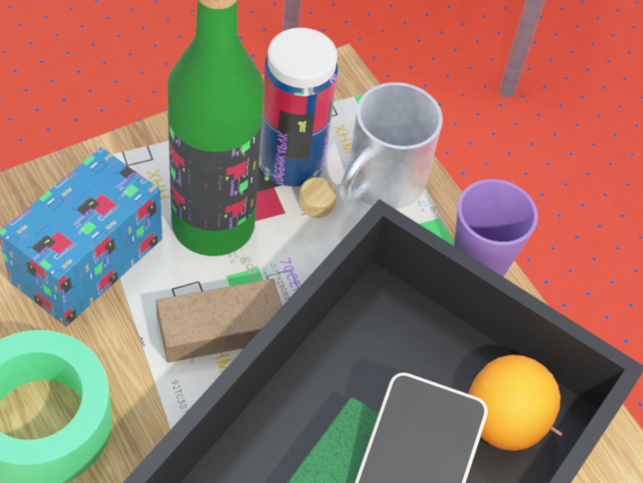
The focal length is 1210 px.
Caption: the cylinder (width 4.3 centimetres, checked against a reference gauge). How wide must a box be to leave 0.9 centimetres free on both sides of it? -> It works out to 6.1 centimetres.
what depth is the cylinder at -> Depth: 145.3 centimetres.
